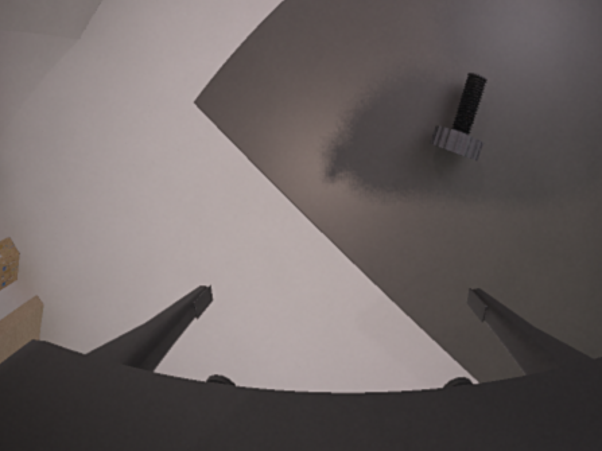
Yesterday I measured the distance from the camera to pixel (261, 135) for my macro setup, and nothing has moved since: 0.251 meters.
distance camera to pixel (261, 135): 0.251 meters.
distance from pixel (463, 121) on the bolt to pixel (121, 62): 1.296 meters.
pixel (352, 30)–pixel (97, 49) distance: 1.353 meters.
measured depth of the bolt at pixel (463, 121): 0.19 meters.
